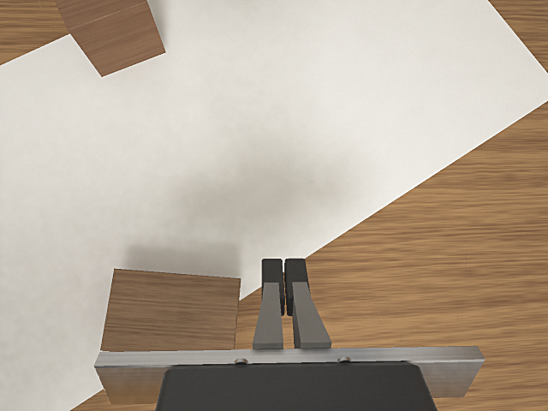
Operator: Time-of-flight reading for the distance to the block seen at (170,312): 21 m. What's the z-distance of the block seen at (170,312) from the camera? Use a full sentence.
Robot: It looks closer to 21 cm, so I'd double-check that 21 m.
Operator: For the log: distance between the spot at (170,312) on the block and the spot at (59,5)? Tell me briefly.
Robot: About 20 cm apart.
